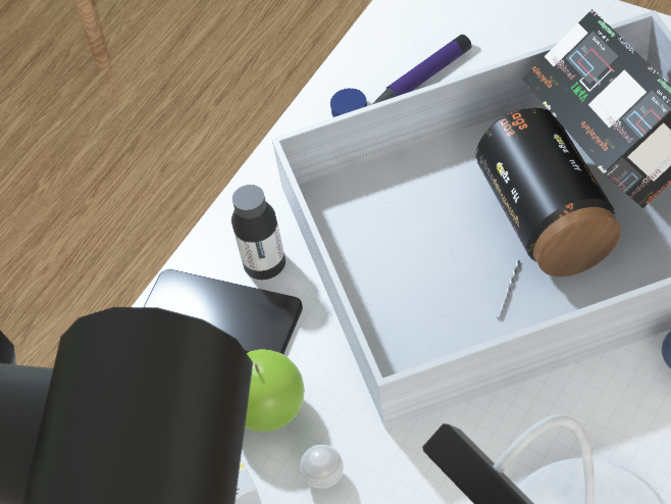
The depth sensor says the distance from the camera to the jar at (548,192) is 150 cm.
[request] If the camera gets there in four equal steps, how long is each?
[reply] 37.5 cm
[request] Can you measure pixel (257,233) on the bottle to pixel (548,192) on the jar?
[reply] 32.4 cm
